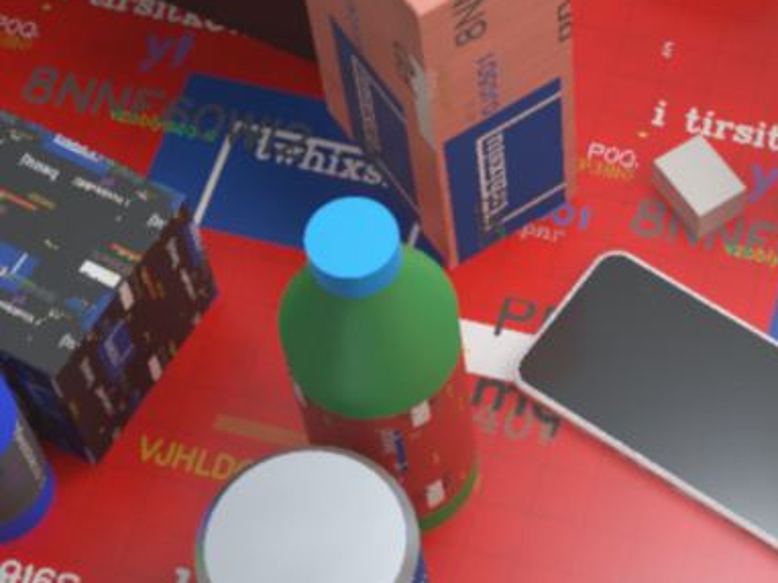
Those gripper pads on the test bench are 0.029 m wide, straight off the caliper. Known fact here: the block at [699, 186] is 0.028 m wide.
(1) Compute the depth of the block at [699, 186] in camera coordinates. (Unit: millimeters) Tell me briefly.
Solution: The depth is 702 mm.
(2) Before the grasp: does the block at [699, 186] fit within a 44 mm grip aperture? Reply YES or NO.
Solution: YES
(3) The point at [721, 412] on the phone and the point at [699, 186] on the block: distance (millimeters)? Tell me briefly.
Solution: It comes to 77 mm.
